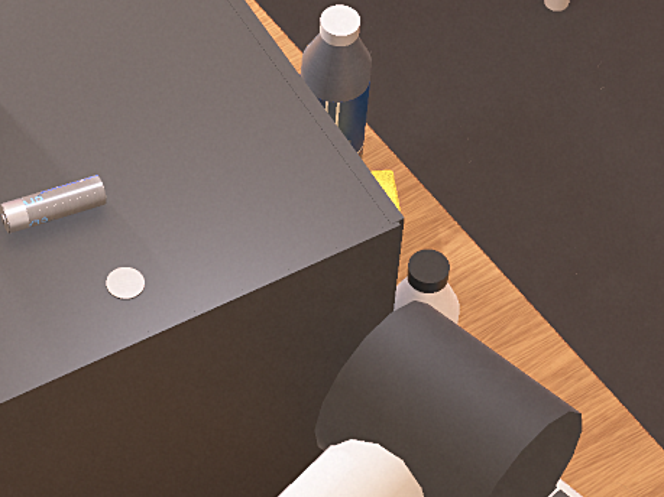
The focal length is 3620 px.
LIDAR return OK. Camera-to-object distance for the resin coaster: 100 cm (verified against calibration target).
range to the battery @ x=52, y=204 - 243 cm
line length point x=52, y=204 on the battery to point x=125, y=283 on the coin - 7 cm
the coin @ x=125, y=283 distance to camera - 242 cm
